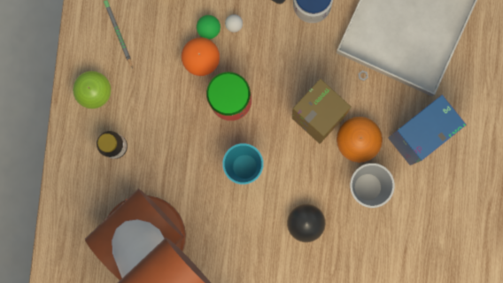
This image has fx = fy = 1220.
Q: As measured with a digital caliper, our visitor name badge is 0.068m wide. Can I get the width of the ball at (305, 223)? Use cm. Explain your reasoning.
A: Depth ≈ 206.5 cm
Opposite edges: (287, 222), (325, 222)
Size in the image = 325 − 287 = 38 px
Real size = depth × size in the image ÷ focal length = 206.5 × 38 ÷ 1220 = 6.4 cm
